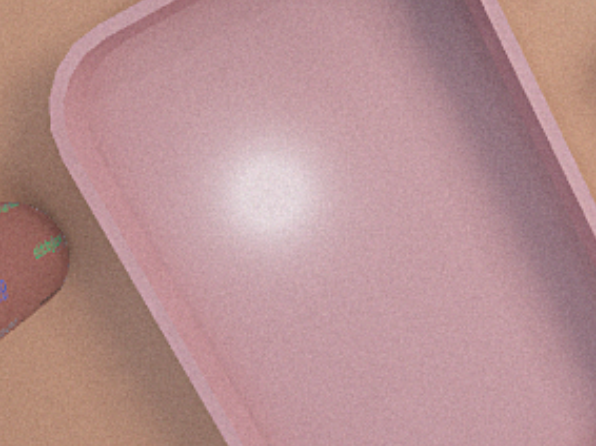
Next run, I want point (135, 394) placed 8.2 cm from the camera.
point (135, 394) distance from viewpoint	40.6 cm
